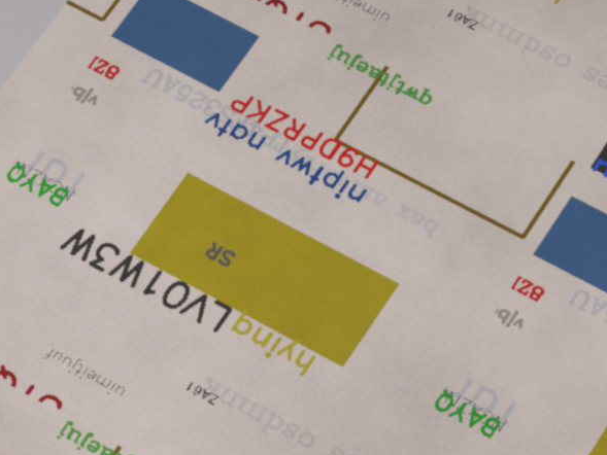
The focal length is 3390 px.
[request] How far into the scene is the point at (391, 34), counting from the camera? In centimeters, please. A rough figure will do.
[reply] 90 cm
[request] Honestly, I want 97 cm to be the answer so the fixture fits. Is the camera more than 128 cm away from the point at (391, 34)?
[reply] no
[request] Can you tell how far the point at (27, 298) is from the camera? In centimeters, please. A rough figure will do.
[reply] 86 cm
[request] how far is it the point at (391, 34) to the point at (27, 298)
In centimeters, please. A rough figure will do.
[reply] 12 cm
